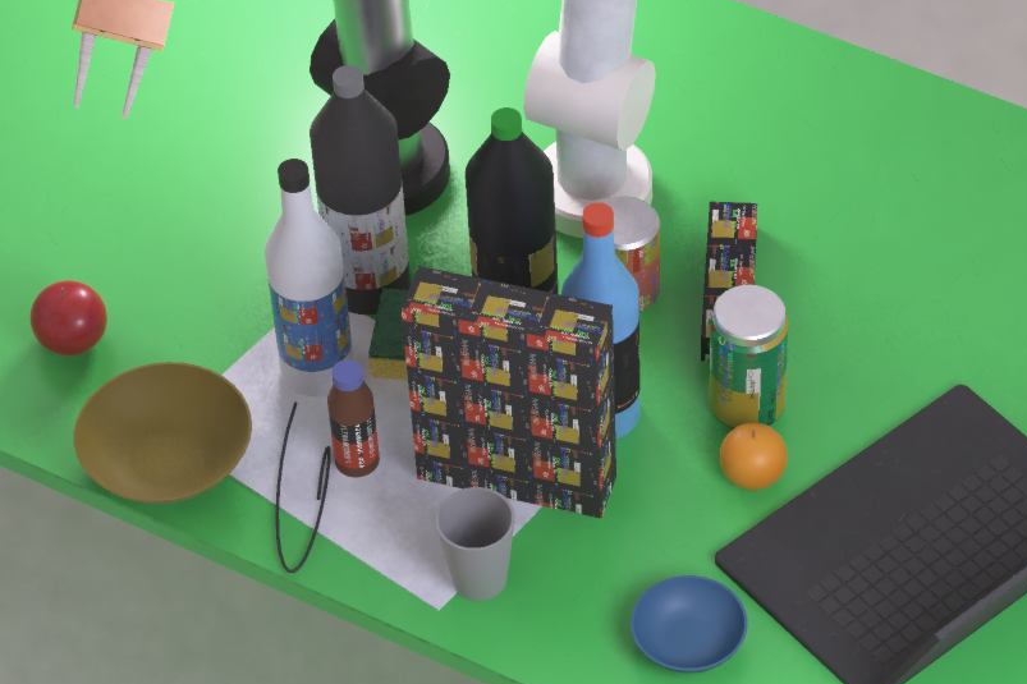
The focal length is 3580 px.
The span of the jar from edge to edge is 0.08m.
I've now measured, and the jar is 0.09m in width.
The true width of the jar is 0.09m.
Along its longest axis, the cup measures 0.13m.
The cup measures 0.08m across.
